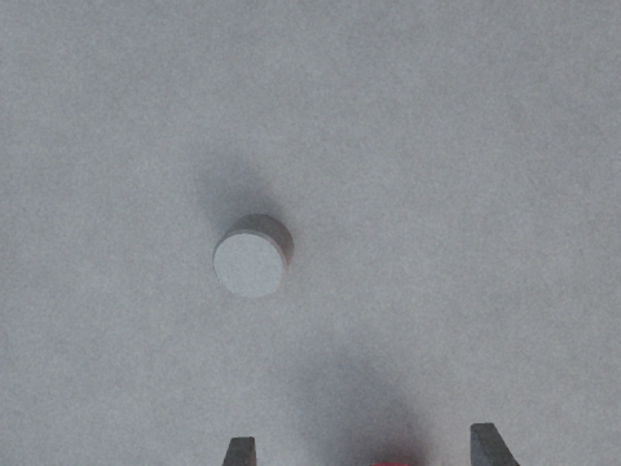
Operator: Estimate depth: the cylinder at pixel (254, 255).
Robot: 20.8 centimeters.
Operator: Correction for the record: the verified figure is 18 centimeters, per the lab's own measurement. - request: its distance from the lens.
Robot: 18 centimeters.
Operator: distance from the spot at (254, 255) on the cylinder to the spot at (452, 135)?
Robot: 8.2 centimeters.
